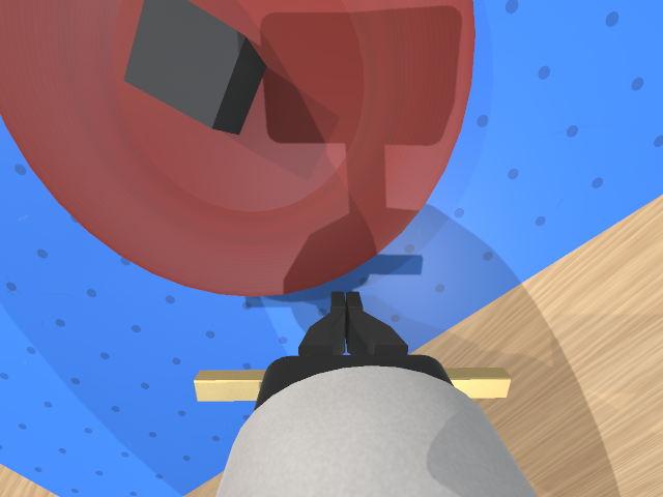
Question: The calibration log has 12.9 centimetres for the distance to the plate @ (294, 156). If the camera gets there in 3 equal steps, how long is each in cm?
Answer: That would be 4.3 cm.

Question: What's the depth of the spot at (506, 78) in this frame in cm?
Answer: That's 12.3 cm.

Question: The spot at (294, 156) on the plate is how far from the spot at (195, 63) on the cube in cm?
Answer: Straight line: 5.1 cm.

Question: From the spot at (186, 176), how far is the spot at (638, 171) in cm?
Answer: Straight line: 22.5 cm.

